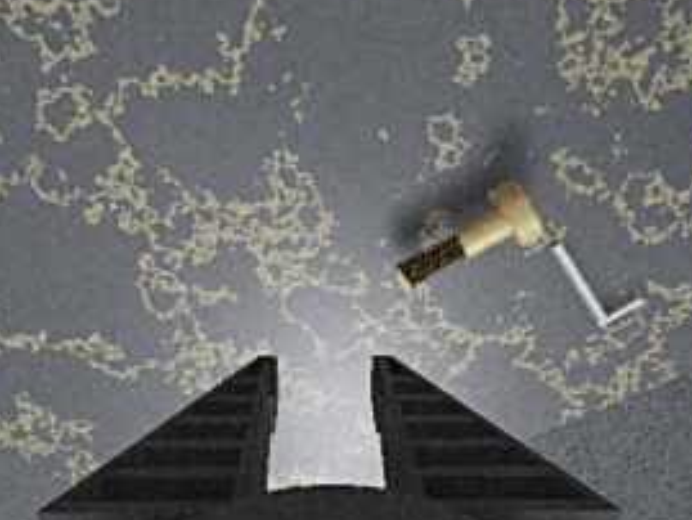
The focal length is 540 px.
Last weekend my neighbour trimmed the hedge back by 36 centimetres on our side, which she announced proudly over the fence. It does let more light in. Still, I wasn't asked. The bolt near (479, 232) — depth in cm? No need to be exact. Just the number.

25

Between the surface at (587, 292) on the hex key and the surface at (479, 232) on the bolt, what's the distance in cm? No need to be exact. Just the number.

8

